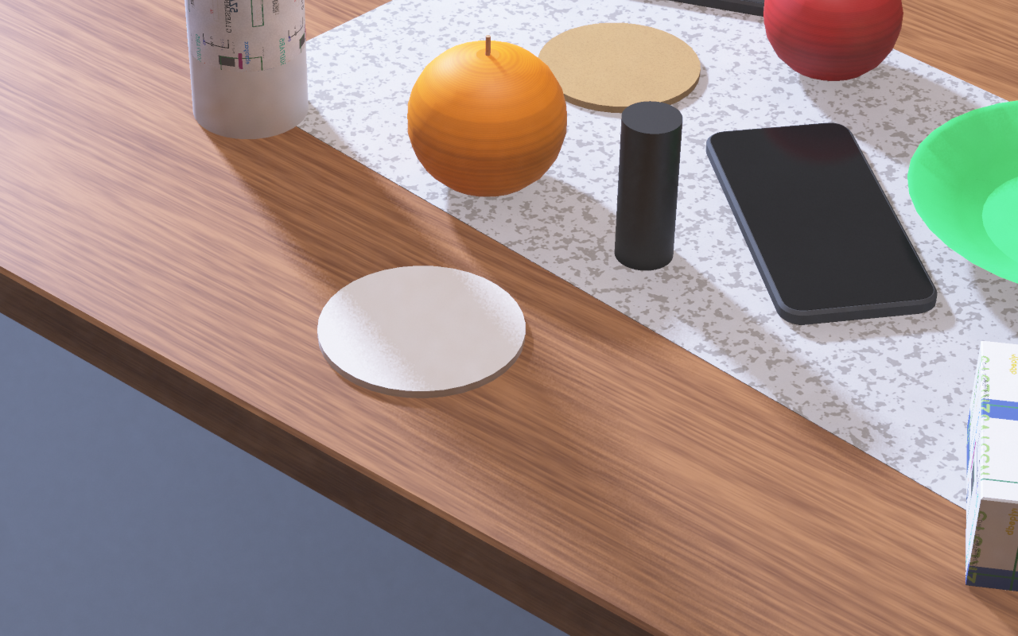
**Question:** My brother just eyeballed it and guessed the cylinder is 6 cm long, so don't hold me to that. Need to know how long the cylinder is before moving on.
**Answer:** It comes to about 8 cm.

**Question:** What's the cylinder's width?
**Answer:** Around 3 cm, I'd say.

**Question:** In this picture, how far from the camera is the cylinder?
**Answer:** Somewhere near 112 cm.

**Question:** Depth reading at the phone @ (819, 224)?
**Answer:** 117 cm from the camera.

